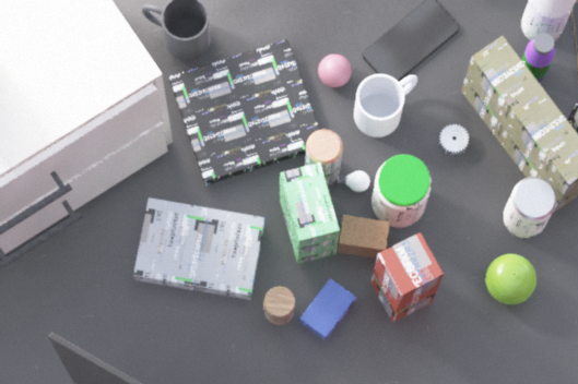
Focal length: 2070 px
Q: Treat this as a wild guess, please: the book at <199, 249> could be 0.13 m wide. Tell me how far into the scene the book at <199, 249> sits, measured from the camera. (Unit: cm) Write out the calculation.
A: Actual span ~ 17.4 cm
Opposite edges: (141, 239), (257, 258)
Span in pixels = sqrt((257 - 141)**2 + (258 - 239)**2) = 118 px
Distance = focal length * actual span / span in pixels = 2070 * 17.4 / 118 = 305.2 cm
